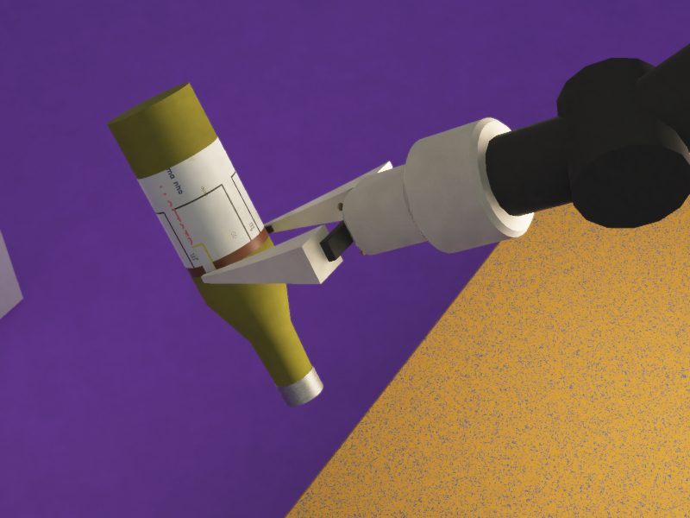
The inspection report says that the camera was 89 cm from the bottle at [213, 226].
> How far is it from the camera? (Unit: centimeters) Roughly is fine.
It's 89 cm, as stated.
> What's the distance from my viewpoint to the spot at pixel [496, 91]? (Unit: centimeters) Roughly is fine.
The depth is 293 cm.
